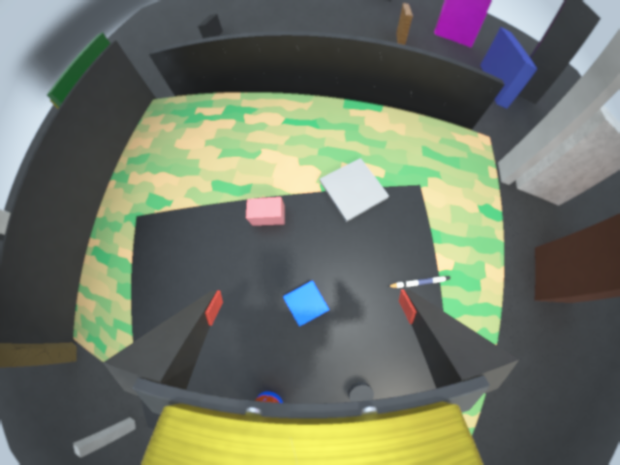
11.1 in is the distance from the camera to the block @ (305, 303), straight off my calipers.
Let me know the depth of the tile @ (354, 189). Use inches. approximately 14 in
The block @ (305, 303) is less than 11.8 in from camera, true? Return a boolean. true
